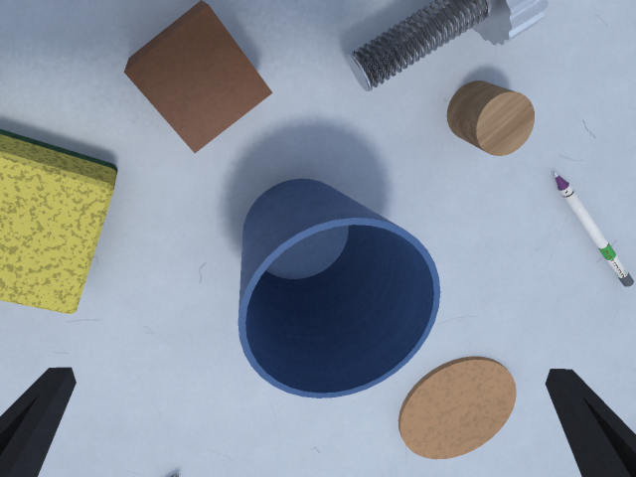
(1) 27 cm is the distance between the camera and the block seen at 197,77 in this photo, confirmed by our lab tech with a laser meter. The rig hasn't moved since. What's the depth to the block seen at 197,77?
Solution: 27 cm.
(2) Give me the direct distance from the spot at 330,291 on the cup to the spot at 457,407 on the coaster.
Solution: 19.5 cm.
